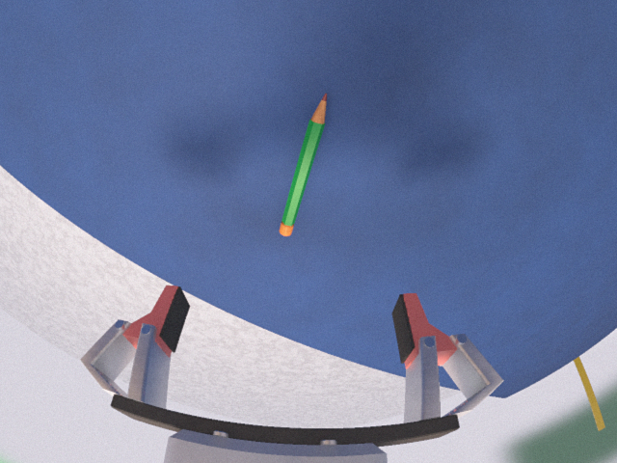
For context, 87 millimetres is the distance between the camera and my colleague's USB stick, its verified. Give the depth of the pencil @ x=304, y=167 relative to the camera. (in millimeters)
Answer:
159
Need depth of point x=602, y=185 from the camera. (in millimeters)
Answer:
166
